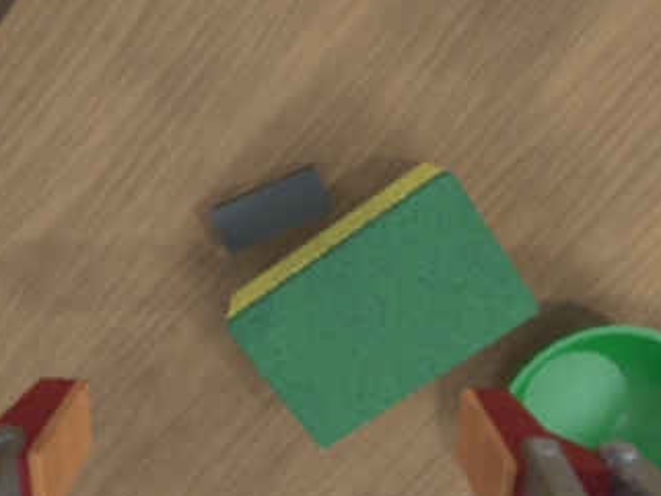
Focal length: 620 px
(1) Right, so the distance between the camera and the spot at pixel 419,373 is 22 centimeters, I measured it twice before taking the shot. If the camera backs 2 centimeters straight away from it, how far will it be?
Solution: 24 centimeters
